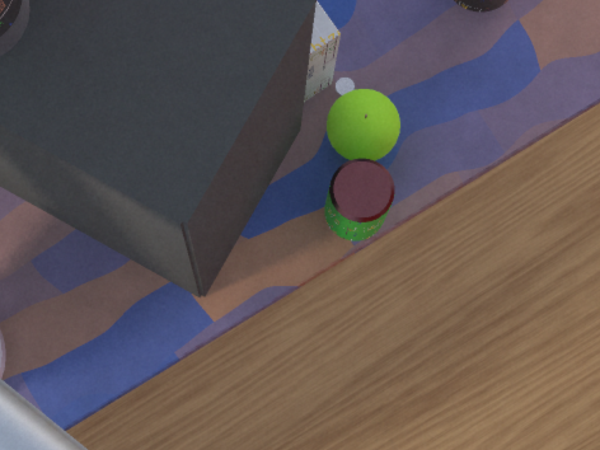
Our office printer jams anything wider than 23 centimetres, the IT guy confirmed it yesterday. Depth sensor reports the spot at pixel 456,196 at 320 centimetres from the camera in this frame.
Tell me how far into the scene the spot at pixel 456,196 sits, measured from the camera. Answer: 320 centimetres
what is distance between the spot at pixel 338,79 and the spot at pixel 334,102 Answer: Around 7 centimetres
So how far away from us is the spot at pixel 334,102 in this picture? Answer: Around 230 centimetres
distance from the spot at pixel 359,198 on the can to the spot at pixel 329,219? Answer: Around 12 centimetres
